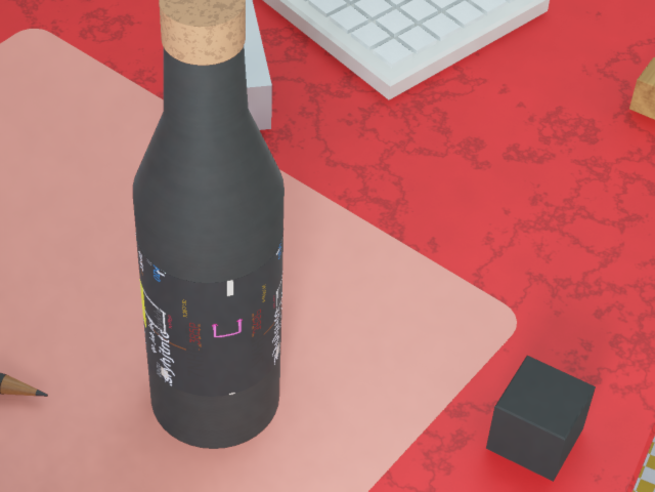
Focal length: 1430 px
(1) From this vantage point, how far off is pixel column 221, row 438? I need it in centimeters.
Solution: approx. 64 cm
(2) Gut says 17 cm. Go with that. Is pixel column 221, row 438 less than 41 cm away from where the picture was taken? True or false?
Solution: false
